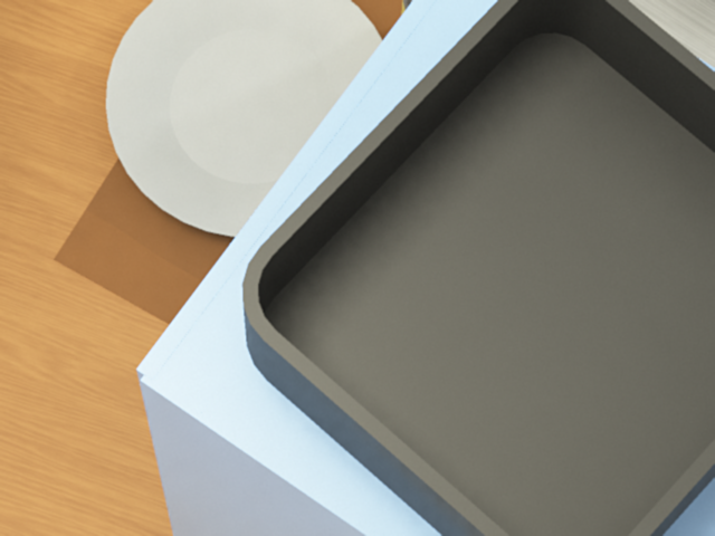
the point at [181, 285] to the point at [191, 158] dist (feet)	0.3
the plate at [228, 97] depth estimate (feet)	7
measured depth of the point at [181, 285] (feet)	6.9
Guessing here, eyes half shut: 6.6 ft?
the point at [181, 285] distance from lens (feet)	6.9
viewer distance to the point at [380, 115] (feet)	5.3
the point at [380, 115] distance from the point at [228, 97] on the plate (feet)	1.7
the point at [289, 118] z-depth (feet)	7
